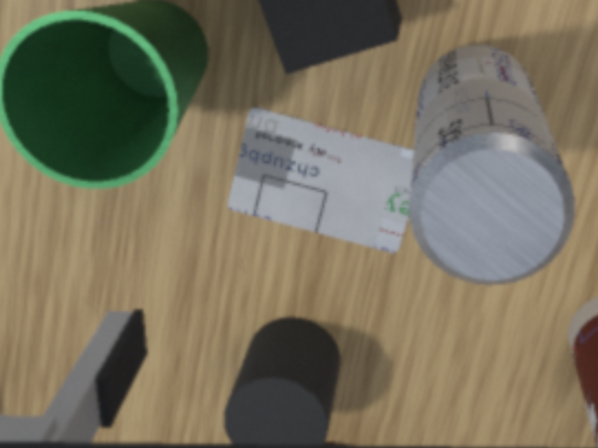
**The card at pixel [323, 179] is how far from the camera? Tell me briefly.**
The camera is 42 centimetres from the card at pixel [323, 179].

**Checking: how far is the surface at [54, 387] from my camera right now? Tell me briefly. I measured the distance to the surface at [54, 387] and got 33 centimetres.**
Depth: 33 centimetres.

